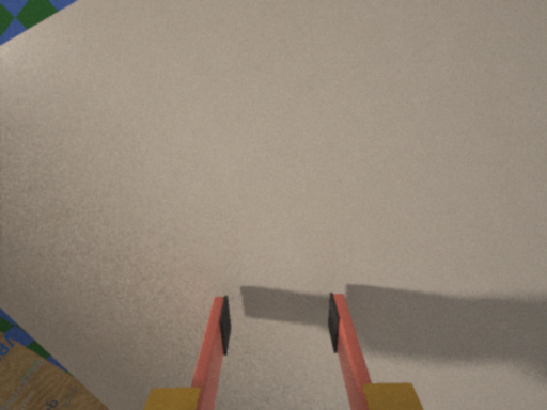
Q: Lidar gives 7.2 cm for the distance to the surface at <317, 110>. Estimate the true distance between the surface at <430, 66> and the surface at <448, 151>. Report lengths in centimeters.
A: 2.1 centimeters
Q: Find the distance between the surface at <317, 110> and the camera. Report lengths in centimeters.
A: 7.2 centimeters
